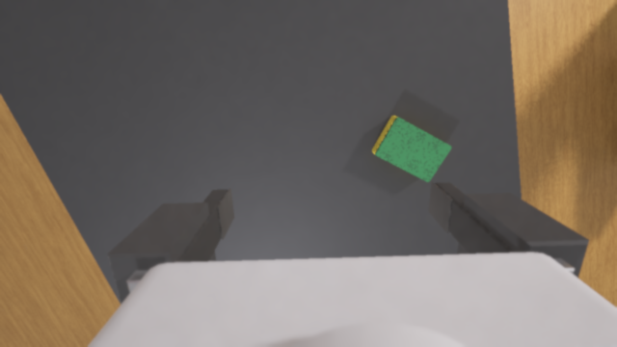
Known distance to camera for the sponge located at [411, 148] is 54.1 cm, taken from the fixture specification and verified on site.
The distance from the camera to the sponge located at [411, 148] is 54.1 cm.
